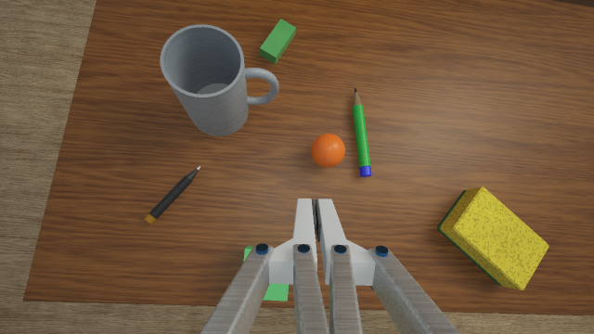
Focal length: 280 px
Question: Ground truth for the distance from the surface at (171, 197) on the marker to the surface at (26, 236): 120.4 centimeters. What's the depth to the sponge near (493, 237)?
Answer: approx. 34.8 centimeters

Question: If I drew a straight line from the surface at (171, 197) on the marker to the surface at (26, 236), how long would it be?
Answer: 120.4 centimeters

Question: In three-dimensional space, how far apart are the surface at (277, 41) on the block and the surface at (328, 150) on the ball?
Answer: approx. 17.3 centimeters

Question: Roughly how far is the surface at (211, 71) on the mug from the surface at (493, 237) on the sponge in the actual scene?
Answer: approx. 40.2 centimeters

